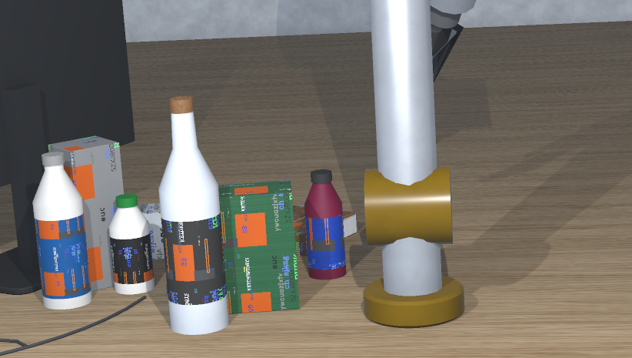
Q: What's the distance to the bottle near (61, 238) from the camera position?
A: Roughly 2.11m.
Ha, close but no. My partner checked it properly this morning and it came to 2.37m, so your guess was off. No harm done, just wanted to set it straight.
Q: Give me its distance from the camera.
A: It's 2.37m away.
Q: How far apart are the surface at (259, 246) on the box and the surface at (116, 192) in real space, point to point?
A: Straight line: 0.3m.
